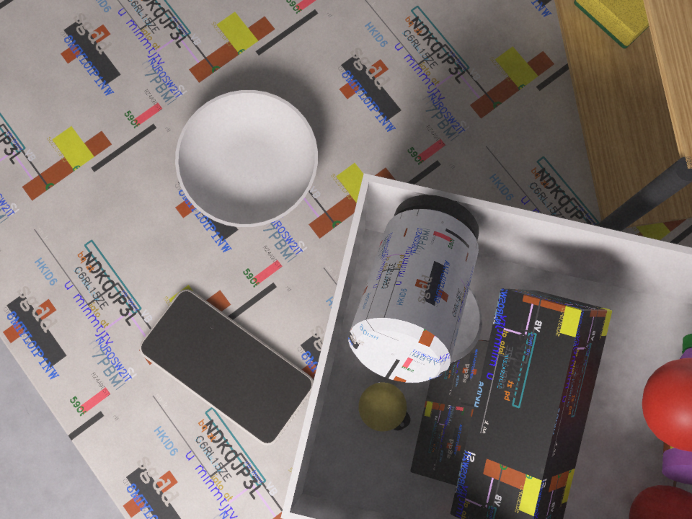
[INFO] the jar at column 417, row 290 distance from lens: 60 cm
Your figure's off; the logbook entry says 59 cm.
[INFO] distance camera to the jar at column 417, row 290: 59 cm
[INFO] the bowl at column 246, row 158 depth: 83 cm
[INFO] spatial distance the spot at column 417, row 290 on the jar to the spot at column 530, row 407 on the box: 13 cm
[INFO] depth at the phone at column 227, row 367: 79 cm
